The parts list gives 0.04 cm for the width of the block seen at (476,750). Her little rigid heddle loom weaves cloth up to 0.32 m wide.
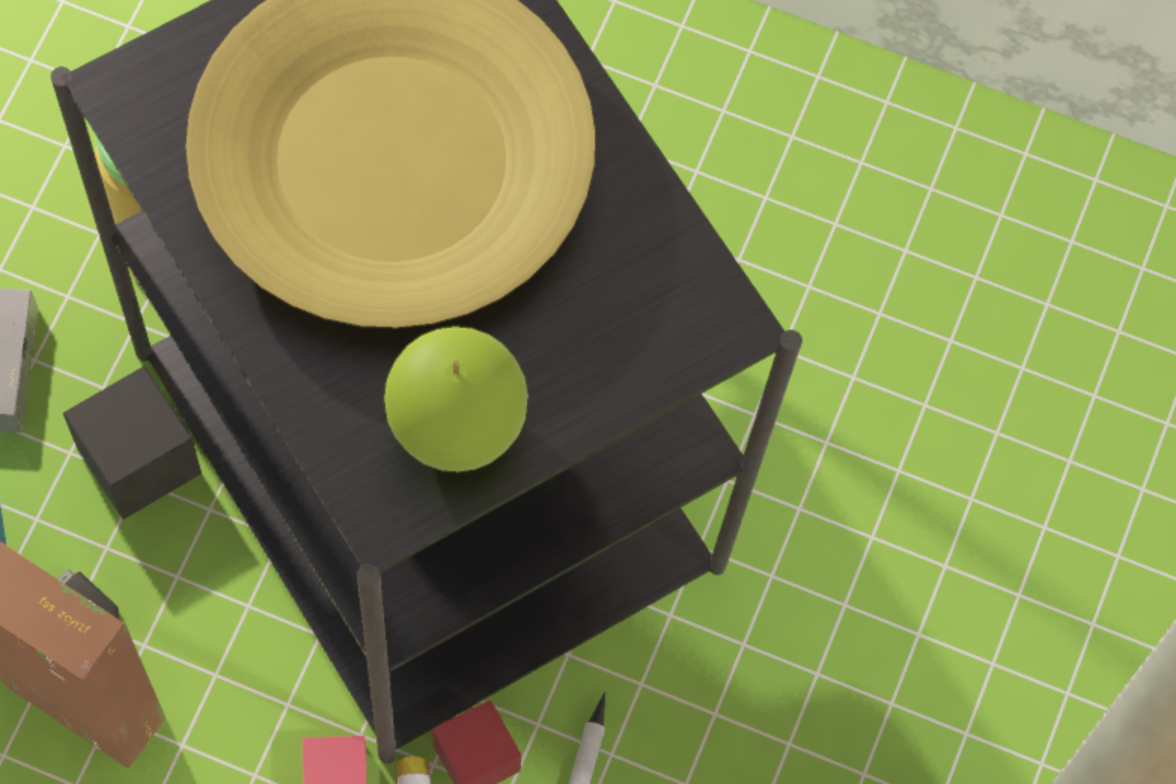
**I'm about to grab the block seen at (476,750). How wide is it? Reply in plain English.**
About 0.04 m, going by the photo. Is 0.04 cm a typo?

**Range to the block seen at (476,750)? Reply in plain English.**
Around 1.33 m.

